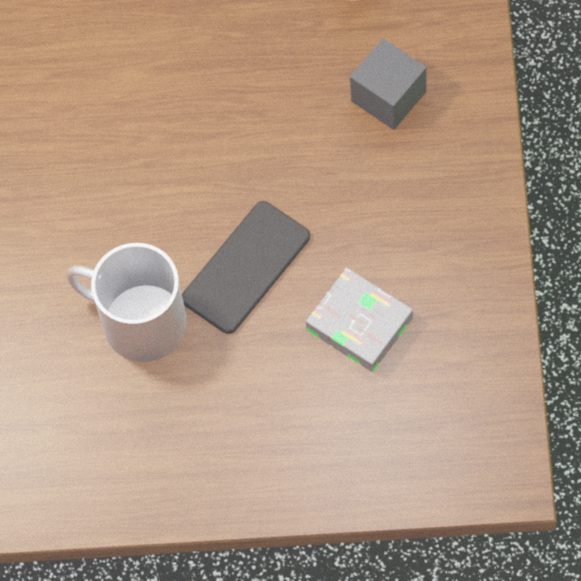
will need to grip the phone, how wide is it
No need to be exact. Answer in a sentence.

I'd say 7 centimetres.

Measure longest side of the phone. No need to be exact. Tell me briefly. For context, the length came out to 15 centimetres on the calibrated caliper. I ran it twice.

15 centimetres.

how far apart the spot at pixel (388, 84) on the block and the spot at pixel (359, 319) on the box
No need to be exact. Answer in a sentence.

It comes to 27 centimetres.

